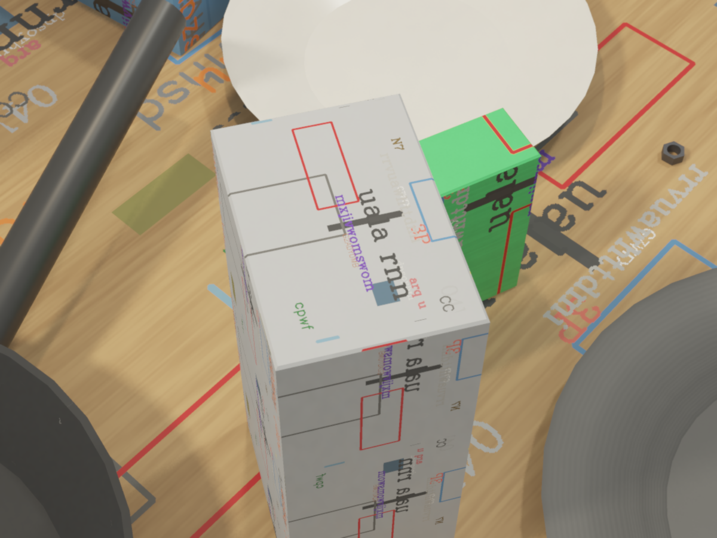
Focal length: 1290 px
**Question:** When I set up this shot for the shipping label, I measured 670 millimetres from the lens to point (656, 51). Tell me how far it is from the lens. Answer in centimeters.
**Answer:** 67 centimetres.

